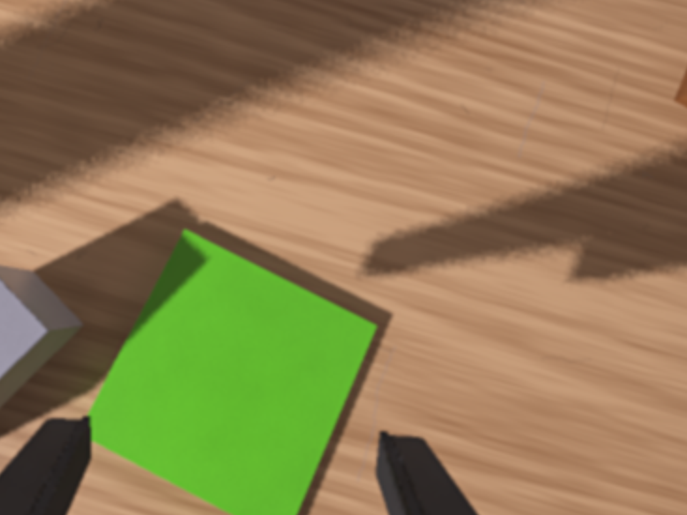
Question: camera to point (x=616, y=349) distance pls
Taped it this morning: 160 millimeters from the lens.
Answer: The answer is 160 millimeters.

